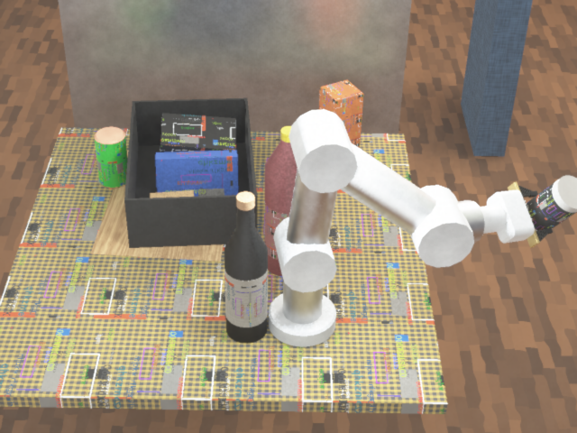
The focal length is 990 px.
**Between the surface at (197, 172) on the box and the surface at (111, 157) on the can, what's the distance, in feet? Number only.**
0.6

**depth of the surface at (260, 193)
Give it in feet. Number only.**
7.1

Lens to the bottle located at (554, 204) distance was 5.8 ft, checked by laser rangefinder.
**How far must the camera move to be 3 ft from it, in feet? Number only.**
2.8

